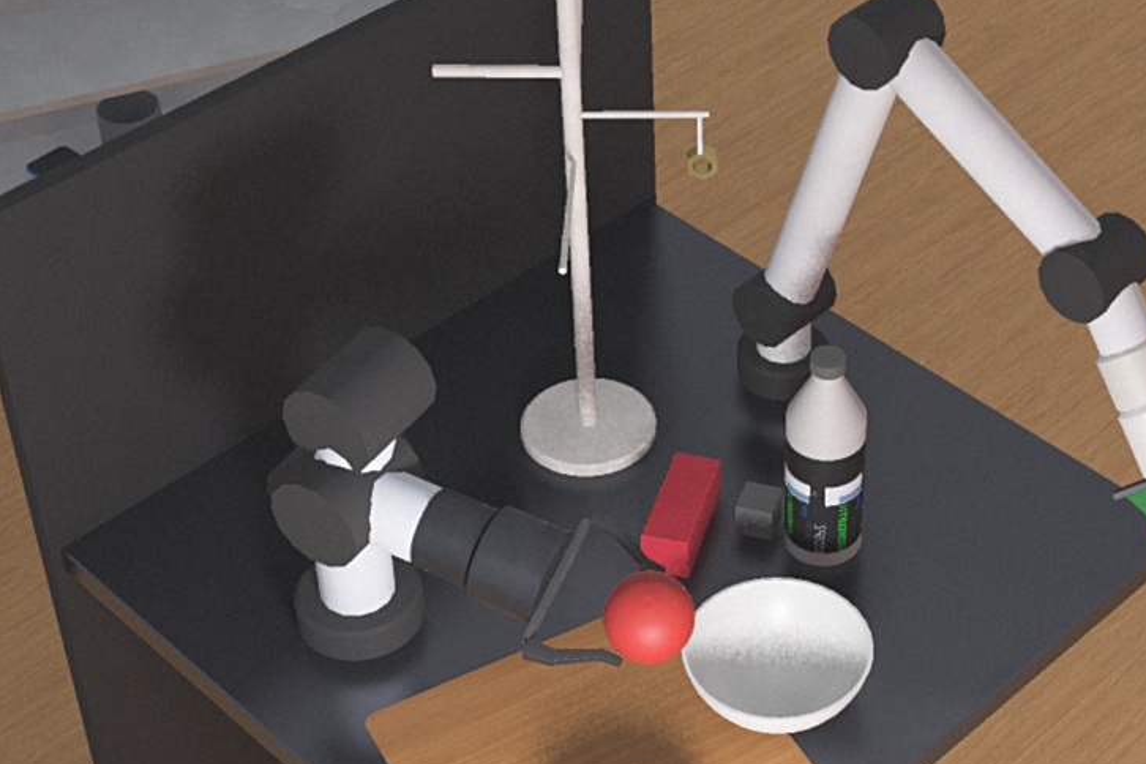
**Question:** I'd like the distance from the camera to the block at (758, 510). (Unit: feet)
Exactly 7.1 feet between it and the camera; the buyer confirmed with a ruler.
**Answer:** That's 7.1 feet.

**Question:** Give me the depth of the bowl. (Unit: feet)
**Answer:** 6.8 feet from the camera.

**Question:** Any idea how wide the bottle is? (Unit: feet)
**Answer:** 0.2 feet

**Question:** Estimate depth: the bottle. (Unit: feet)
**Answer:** The depth is 6.8 feet.

